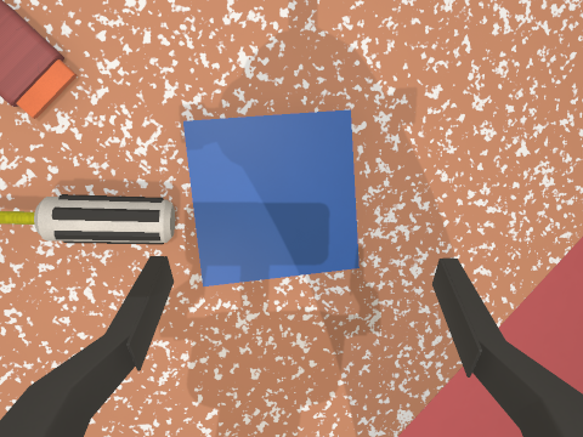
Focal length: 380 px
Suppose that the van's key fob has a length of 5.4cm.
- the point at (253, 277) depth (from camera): 22.4cm.
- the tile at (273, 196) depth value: 21.9cm.
